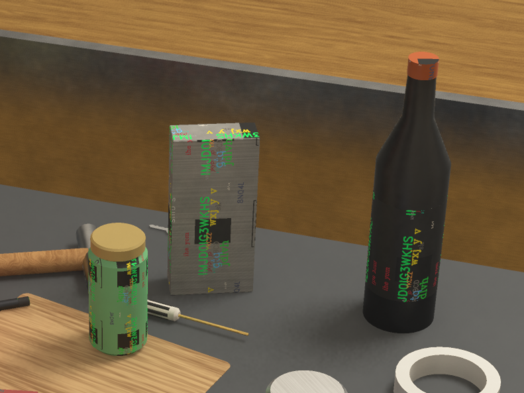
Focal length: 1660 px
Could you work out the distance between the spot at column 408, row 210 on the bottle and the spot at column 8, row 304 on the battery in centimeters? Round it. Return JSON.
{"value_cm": 44}

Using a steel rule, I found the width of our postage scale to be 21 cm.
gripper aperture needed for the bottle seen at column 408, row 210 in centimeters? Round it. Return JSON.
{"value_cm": 8}

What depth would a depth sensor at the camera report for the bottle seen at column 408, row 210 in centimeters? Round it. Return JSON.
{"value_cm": 168}

